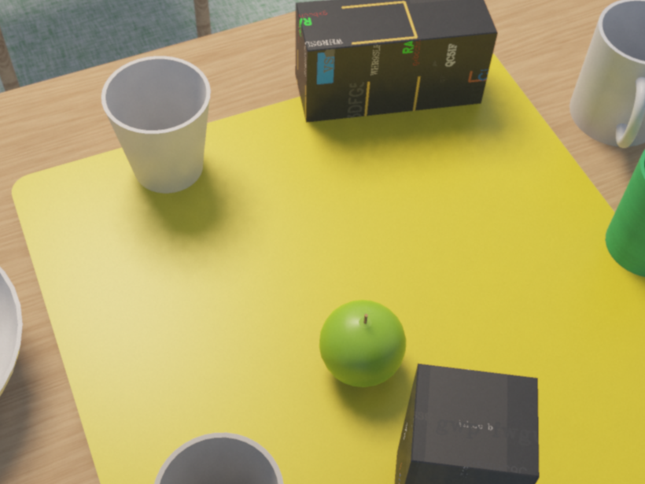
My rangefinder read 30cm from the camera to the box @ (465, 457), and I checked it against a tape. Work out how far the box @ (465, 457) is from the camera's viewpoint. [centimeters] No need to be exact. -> The camera is 30cm from the box @ (465, 457).
